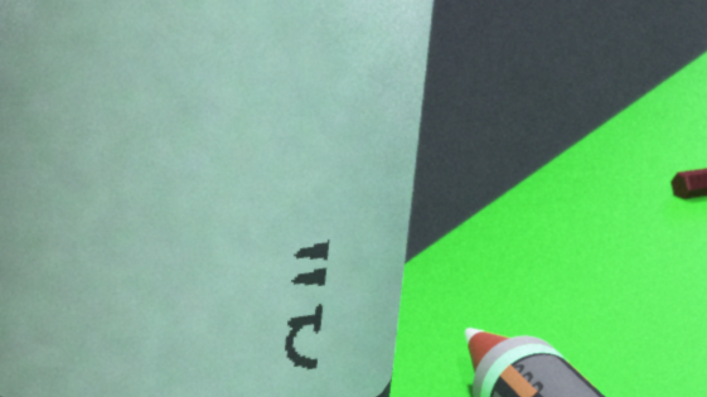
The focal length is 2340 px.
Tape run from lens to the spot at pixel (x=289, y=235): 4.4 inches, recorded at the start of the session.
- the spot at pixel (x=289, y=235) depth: 4.4 inches.
